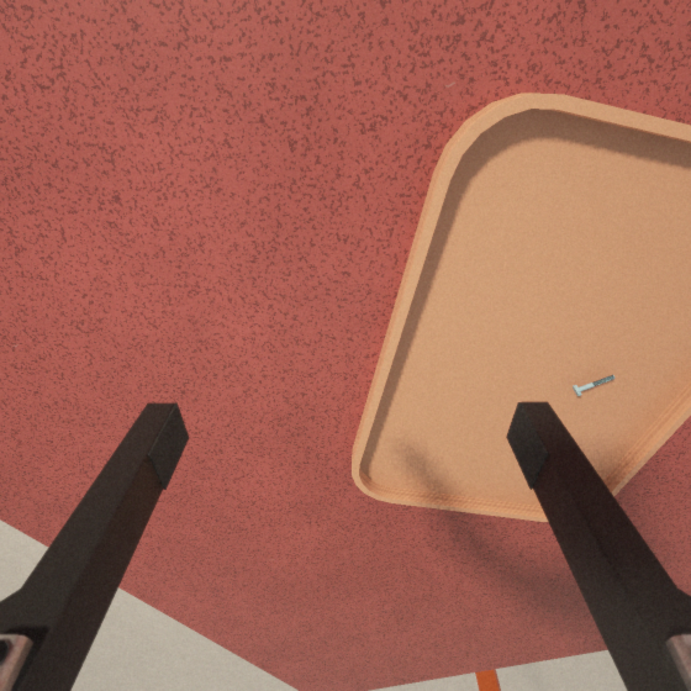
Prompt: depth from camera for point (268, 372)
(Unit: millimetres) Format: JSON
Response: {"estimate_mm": 247}

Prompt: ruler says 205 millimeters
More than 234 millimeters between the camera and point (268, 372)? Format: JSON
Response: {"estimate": false}

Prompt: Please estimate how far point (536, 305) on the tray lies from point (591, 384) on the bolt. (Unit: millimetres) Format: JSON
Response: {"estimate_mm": 60}

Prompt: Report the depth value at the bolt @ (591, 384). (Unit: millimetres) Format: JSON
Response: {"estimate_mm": 200}

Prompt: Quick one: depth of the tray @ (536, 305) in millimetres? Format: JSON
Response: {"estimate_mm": 179}

